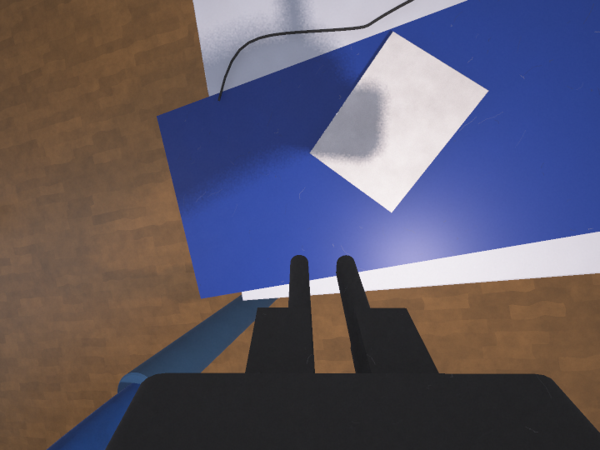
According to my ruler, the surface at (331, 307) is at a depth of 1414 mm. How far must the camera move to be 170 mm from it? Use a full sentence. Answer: That would be 1244 mm.
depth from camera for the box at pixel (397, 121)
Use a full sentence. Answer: The distance from the camera to the box at pixel (397, 121) is 392 mm.
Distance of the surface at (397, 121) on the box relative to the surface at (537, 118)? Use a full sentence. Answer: The segment joining the surface at (397, 121) on the box and the surface at (537, 118) has a length of 162 mm.
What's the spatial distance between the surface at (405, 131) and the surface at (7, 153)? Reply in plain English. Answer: Straight-line distance, the surface at (405, 131) to the surface at (7, 153): 2384 mm.
